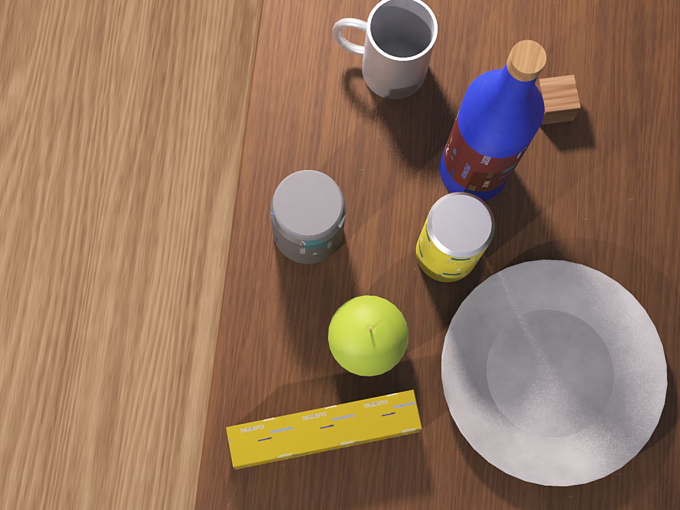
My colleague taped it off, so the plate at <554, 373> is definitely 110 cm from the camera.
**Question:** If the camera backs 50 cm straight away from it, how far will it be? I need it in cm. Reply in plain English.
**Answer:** Going by the figure you gave, it's 160 cm.

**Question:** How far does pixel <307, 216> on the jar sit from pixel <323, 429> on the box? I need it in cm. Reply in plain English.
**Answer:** I get 20.2 cm.

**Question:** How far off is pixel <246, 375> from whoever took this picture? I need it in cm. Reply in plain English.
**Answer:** 109.4 cm.

